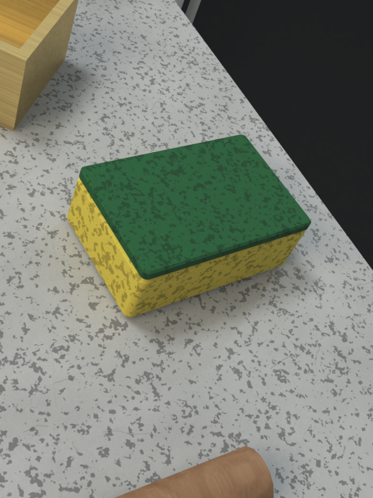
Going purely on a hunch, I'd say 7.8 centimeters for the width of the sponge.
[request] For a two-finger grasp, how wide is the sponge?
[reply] It measures about 7.2 centimeters.
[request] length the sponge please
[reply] About 10.5 centimeters.
